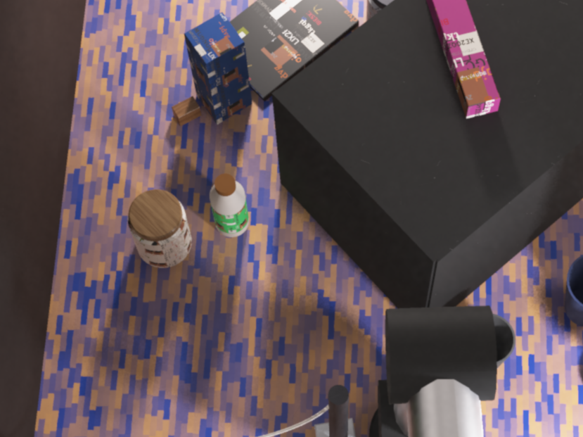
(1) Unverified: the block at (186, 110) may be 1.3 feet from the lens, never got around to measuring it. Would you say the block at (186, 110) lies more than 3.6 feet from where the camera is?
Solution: yes
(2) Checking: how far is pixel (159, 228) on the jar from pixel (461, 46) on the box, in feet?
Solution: 1.6 feet
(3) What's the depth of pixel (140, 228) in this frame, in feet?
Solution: 6.6 feet
